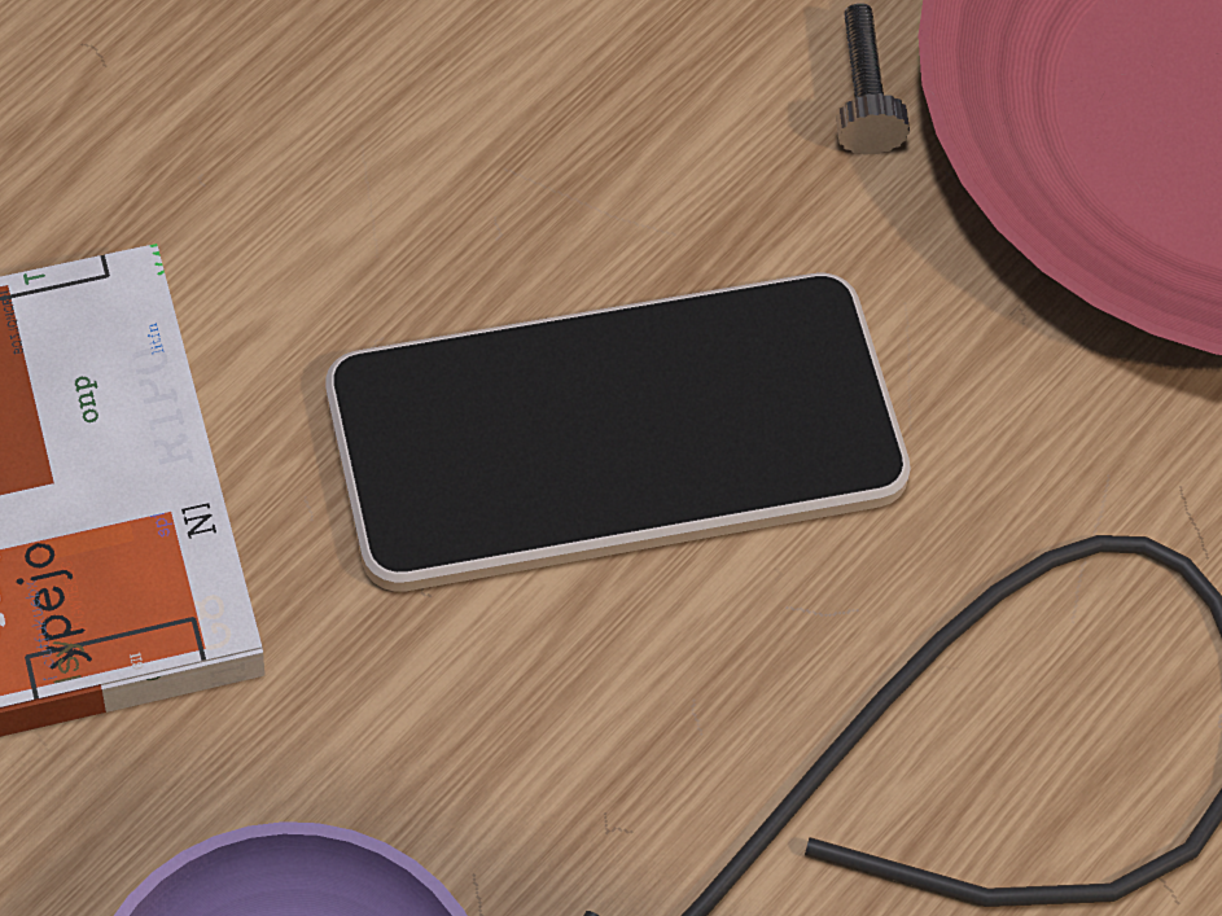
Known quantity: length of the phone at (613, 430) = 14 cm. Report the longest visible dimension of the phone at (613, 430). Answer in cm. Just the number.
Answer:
14
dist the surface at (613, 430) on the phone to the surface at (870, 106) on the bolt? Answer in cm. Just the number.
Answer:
11.6
